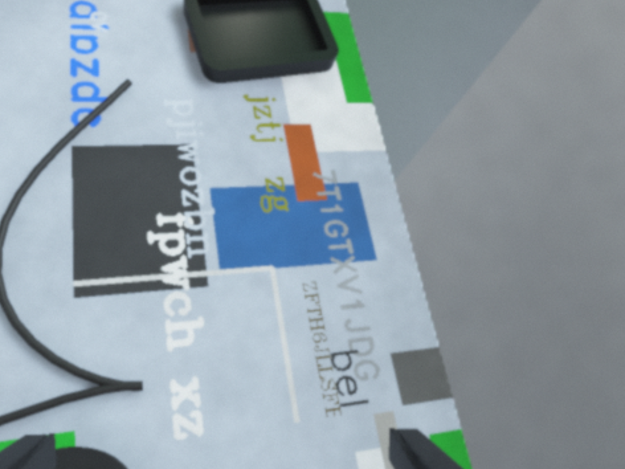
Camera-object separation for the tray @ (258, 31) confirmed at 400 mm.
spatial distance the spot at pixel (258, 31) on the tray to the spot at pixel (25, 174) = 209 mm
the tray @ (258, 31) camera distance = 400 mm
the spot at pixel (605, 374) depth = 661 mm
